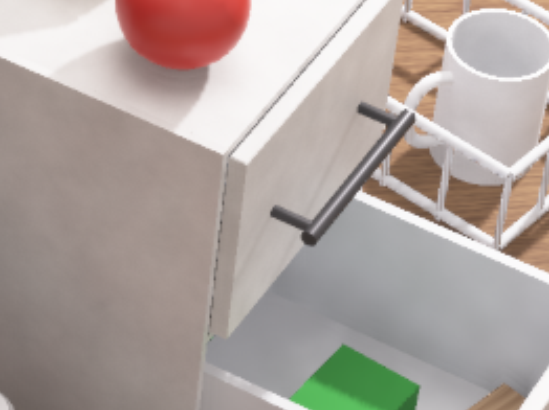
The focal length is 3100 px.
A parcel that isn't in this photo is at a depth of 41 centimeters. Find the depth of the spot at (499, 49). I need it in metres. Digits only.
2.29
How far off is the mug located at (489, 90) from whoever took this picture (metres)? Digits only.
2.22
